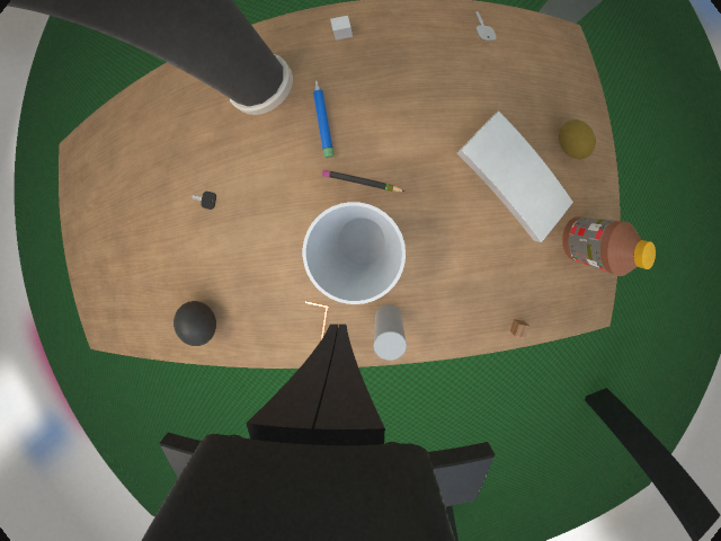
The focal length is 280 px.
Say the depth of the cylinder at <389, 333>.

10.7 inches.

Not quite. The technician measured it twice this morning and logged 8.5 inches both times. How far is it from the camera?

8.5 inches.

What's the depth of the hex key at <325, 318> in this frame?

11.3 inches.

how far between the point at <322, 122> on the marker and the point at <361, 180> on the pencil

2.7 inches.

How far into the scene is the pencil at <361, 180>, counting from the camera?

9.8 inches.

